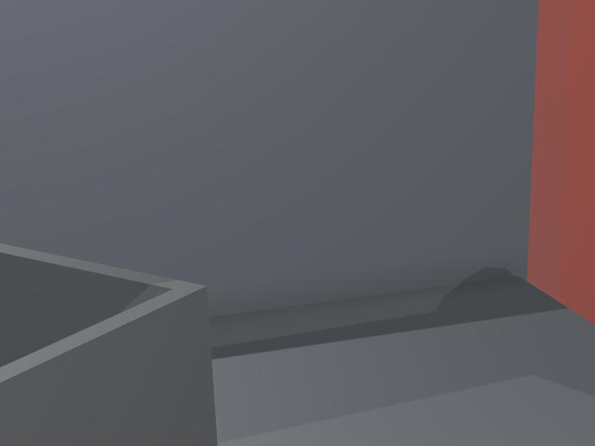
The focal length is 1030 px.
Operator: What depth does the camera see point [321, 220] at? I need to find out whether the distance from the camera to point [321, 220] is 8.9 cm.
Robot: Around 110.2 cm
